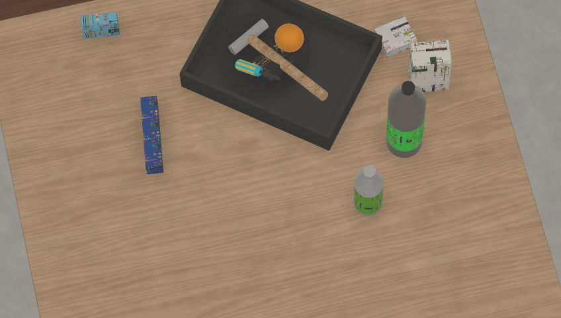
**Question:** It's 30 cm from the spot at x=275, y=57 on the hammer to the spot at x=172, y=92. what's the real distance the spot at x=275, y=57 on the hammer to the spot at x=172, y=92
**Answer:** 30 cm

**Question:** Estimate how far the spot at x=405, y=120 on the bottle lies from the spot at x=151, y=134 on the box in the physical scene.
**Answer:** 70 cm

